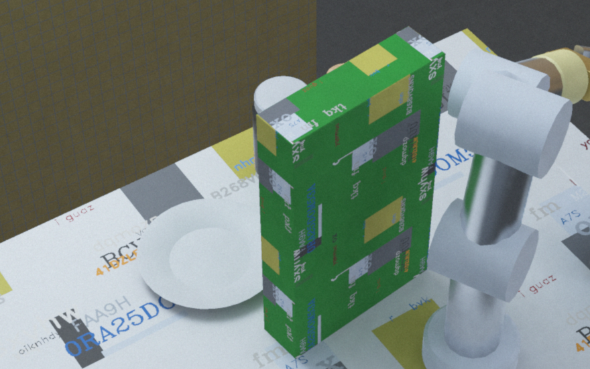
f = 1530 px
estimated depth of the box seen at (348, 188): 1.45 meters
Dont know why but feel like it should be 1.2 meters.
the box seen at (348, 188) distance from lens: 1.45 meters
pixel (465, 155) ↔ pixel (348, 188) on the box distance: 0.36 meters
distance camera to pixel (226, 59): 2.26 meters
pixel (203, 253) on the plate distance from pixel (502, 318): 0.35 meters
